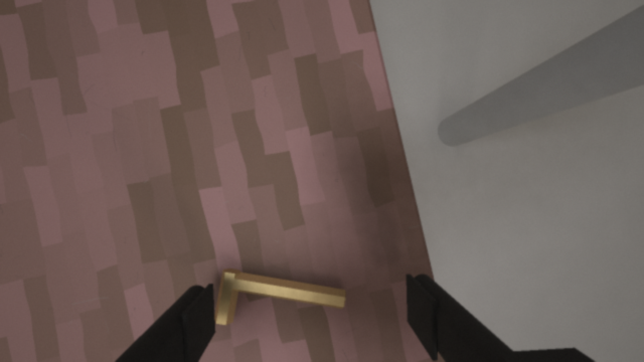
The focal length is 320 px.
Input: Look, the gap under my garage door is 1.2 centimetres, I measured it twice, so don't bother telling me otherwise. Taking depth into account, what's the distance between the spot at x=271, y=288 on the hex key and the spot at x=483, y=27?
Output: 109.2 centimetres
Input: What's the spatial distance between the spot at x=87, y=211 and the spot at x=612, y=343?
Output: 133.2 centimetres
